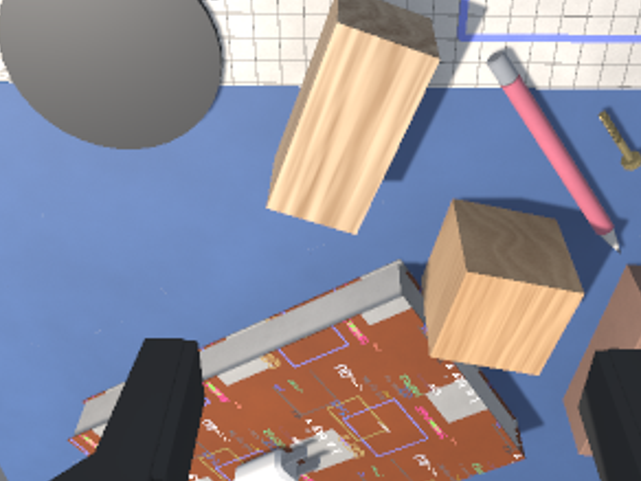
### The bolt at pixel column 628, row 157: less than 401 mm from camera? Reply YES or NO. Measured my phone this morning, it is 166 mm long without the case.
YES.

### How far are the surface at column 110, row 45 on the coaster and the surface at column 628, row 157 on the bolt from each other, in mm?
241

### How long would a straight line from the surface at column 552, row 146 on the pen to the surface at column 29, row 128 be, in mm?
244

